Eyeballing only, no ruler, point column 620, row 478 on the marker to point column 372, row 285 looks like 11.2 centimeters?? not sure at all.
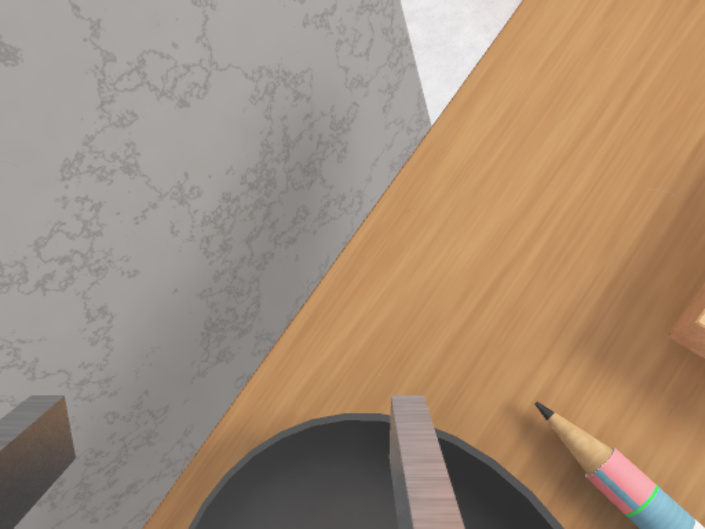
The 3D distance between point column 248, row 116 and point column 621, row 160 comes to 46.8 centimeters.
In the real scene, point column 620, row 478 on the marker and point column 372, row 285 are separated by 14.9 centimeters, point to point.
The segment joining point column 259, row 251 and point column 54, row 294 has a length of 31.2 centimeters.
